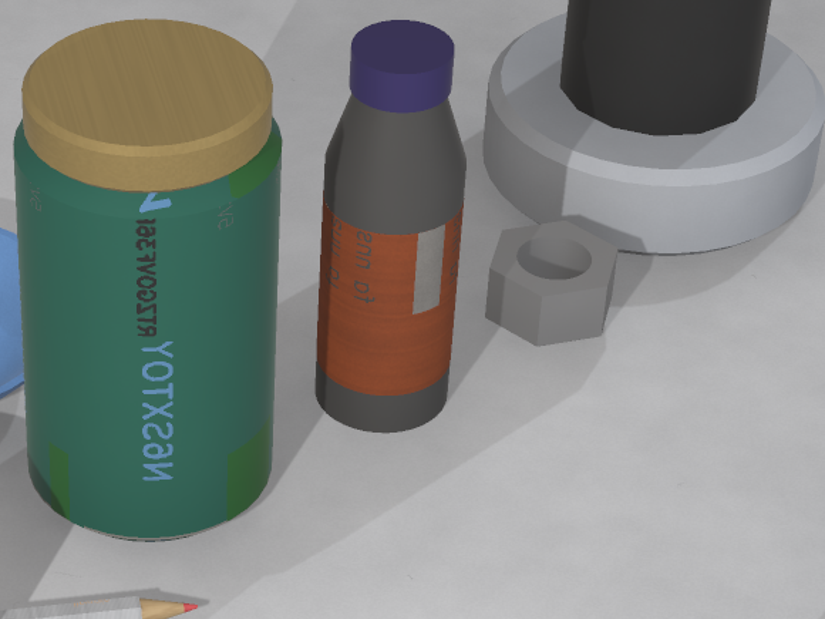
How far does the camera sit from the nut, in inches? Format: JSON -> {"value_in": 35.4}
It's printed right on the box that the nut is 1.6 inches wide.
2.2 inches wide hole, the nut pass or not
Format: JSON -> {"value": true}
